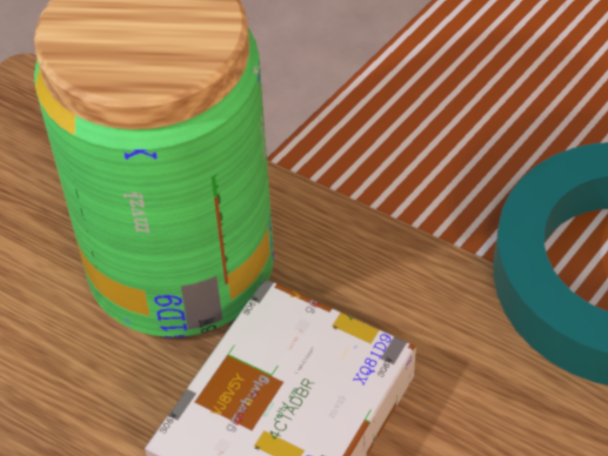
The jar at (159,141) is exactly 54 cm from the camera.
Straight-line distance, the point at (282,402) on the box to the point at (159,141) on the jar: 14 cm.
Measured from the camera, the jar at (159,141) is 54 cm away.
